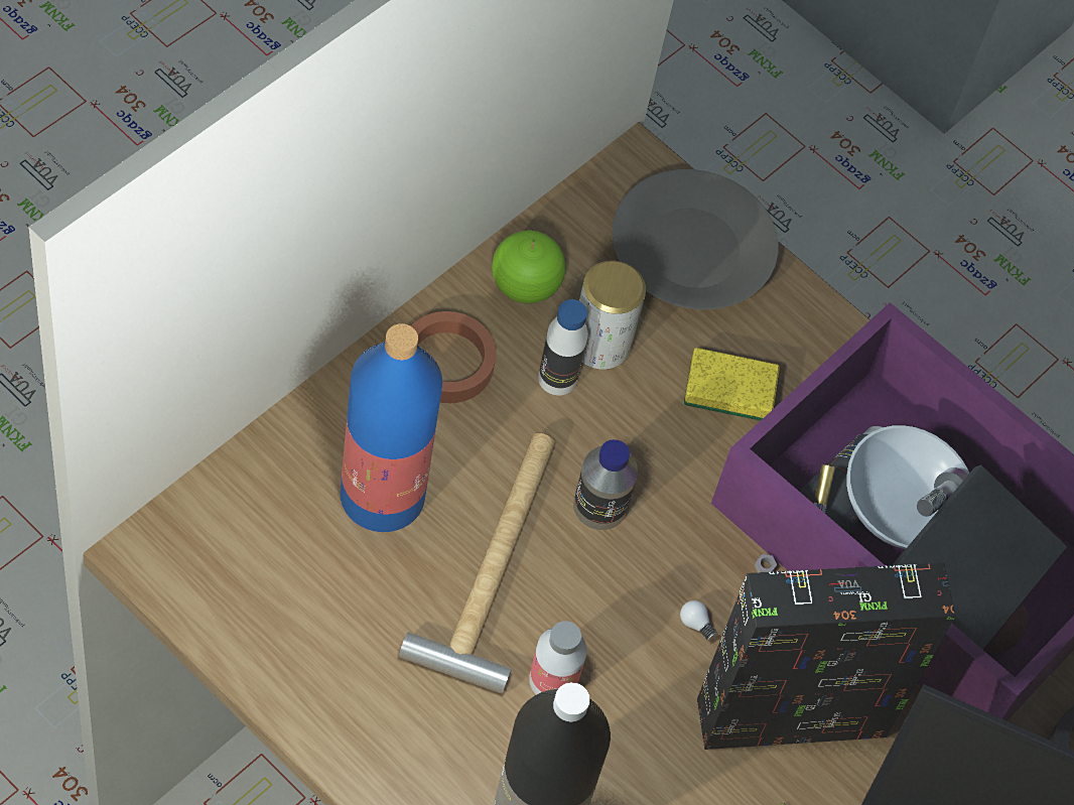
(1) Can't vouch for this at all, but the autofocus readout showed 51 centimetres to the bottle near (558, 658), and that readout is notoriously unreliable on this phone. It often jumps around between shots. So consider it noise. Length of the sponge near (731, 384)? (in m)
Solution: 0.09
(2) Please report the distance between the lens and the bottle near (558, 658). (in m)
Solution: 2.53
